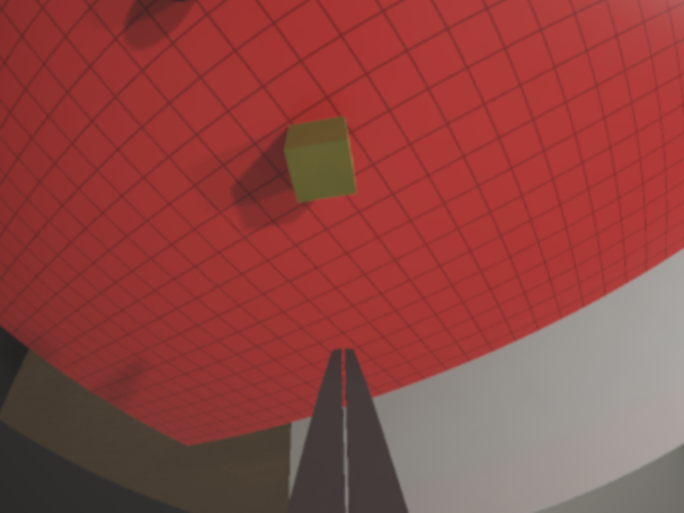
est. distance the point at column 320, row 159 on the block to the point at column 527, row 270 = 194 mm
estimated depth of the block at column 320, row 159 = 189 mm
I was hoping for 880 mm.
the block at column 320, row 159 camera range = 189 mm
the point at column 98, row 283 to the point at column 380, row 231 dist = 227 mm
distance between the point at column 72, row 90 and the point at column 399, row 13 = 187 mm
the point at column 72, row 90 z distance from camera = 182 mm
